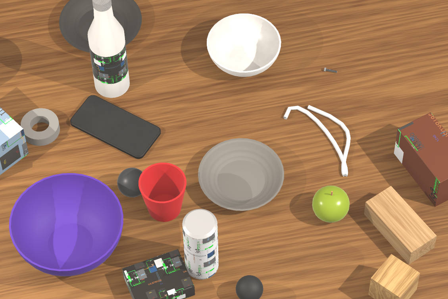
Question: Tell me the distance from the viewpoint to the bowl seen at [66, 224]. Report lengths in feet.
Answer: 7.9

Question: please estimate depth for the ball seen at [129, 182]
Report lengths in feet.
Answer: 7.9

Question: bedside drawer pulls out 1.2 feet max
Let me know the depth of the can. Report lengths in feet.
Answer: 7.4

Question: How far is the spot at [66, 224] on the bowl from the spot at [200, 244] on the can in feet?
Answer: 0.9

